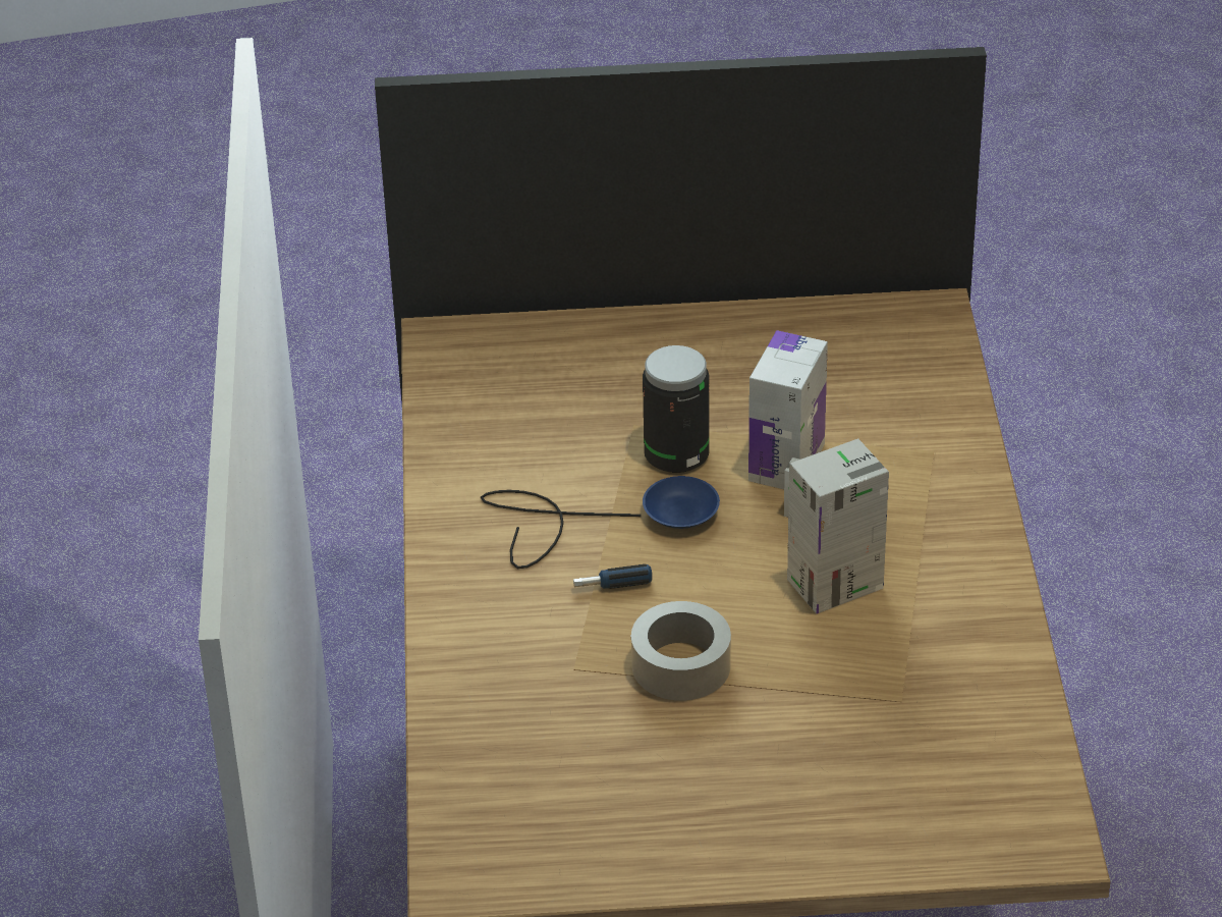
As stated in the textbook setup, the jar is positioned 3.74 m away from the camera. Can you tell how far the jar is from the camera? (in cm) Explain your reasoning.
Distance from the camera = 374.0 cm, as given
There's nothing to calculate: the depth is 374.0 cm.
